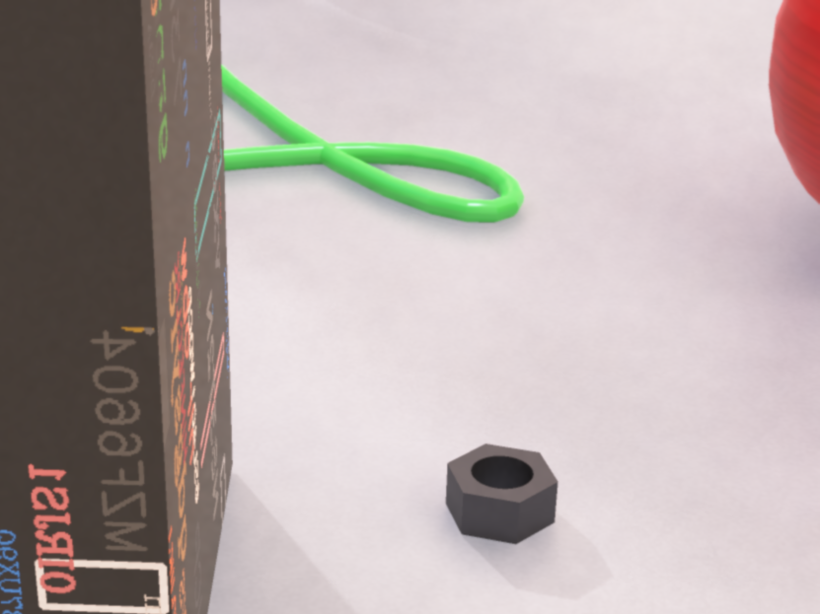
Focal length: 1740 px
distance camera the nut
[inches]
8.9 in.
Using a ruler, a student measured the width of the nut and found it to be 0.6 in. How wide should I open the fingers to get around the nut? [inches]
0.6 in.
